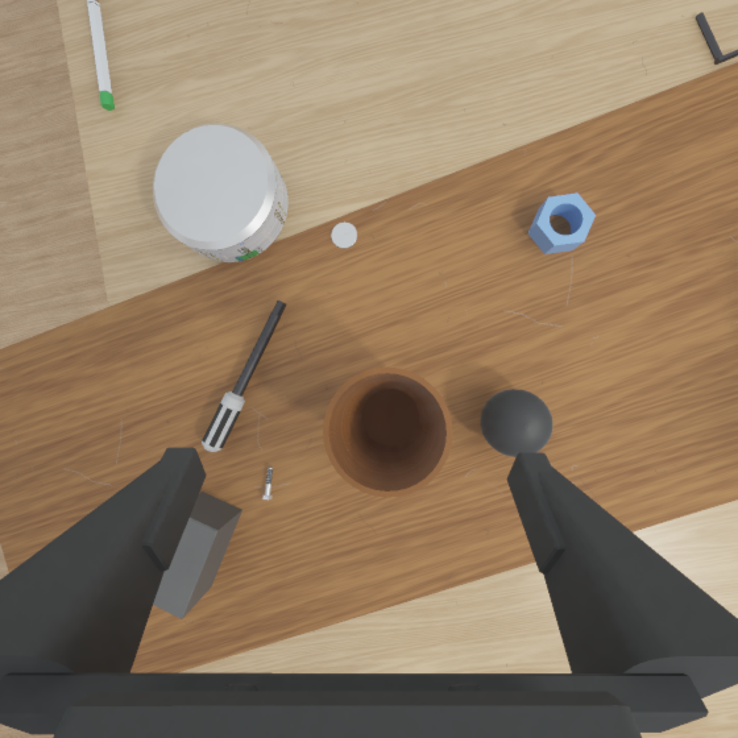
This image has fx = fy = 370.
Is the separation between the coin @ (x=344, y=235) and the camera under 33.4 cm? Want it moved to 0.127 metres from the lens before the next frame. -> yes
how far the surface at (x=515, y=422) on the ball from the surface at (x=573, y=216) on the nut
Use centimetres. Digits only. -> 14.7
